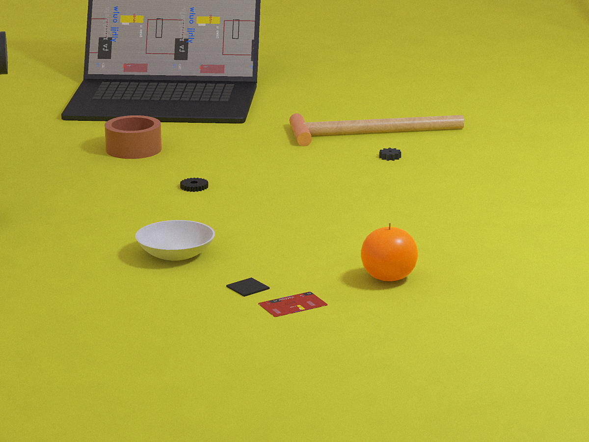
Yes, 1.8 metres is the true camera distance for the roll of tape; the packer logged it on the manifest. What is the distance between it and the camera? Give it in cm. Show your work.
Depth = 180.0 cm, as given
So the depth is 180.0 cm.
